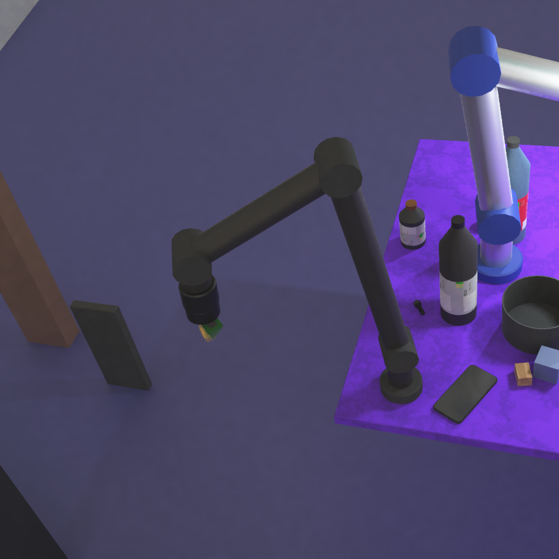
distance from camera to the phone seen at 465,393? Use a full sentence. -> The distance from the camera to the phone seen at 465,393 is 190cm.
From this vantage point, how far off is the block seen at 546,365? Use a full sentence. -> The distance between the lens and the block seen at 546,365 is 186cm.
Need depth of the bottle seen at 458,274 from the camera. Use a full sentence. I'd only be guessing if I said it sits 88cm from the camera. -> Along the camera's viewing axis, the bottle seen at 458,274 is 192cm out.
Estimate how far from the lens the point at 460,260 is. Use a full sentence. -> The camera sees the point at 460,260 at a depth of 189cm.
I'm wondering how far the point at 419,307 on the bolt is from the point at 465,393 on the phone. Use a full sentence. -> The point at 465,393 on the phone and the point at 419,307 on the bolt are 28cm apart.
